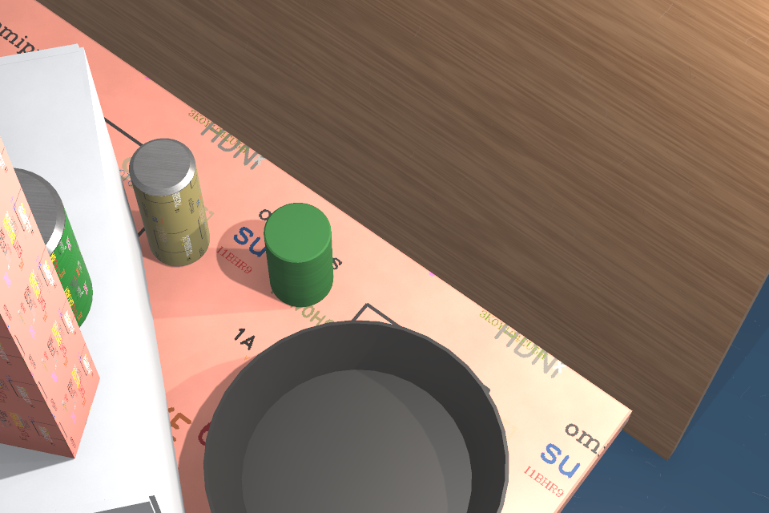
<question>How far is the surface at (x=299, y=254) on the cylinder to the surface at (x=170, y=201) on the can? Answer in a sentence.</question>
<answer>They're about 0.11 m apart.</answer>
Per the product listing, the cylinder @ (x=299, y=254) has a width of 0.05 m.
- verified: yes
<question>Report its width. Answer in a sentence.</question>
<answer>The answer is 0.05 m.</answer>
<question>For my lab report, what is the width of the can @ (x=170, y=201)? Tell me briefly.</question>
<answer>0.05 m</answer>
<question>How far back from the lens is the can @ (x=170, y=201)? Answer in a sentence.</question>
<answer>That's 1.16 m.</answer>
